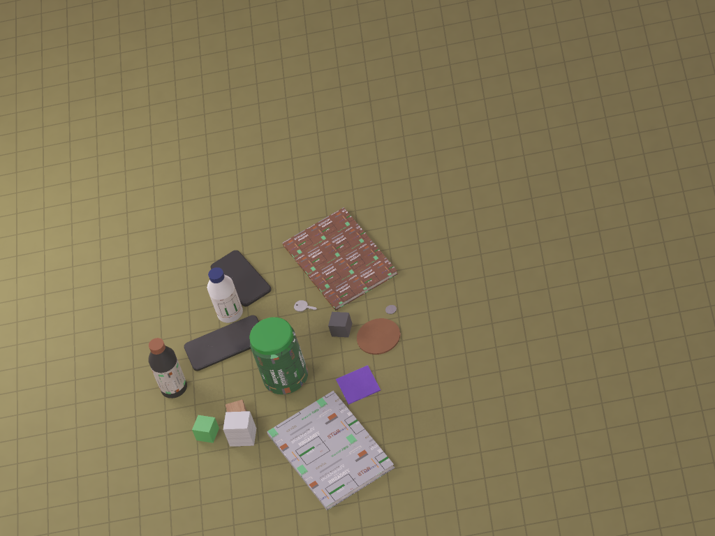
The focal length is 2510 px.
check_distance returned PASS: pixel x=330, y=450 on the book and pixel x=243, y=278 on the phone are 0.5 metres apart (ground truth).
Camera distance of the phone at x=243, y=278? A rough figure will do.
5.2 metres.

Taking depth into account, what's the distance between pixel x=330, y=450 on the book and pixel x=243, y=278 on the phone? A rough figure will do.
Using the given value, 0.5 metres.

